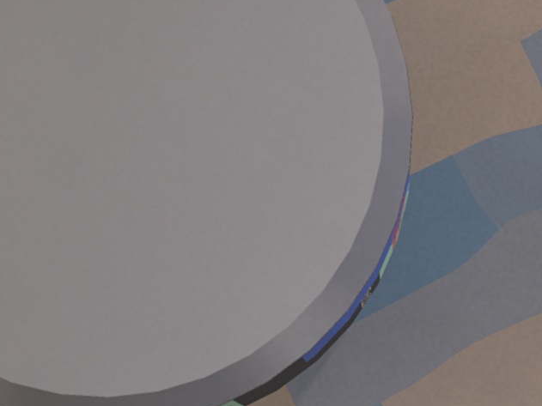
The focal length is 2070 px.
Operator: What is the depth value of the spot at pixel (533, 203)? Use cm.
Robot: 32
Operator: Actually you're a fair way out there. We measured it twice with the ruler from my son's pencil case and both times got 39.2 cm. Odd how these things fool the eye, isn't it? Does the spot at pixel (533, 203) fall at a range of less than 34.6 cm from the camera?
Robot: No
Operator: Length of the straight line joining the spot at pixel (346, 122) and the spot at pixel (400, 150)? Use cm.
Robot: 1.1
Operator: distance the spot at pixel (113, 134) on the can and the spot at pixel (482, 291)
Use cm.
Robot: 8.1
